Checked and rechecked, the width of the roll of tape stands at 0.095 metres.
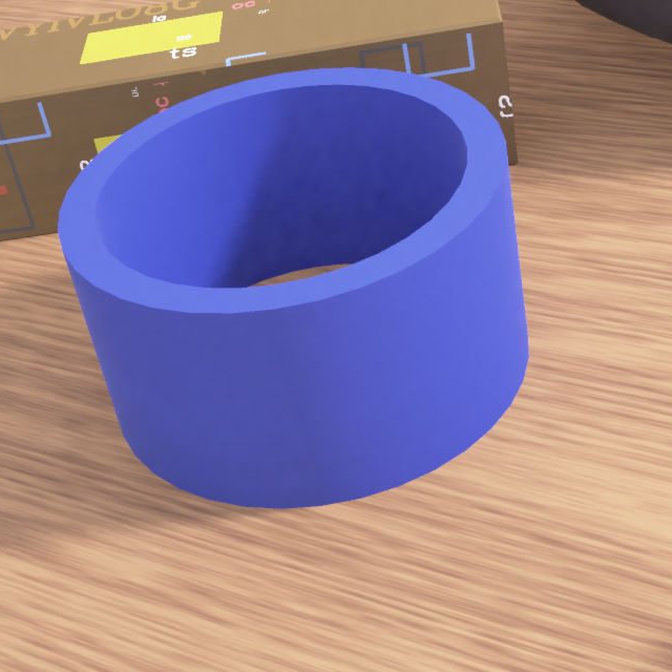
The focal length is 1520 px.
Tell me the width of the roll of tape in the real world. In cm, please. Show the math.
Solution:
Real size ≈ 9.5 cm (from the question)
There's nothing to calculate: the width is 9.5 cm.
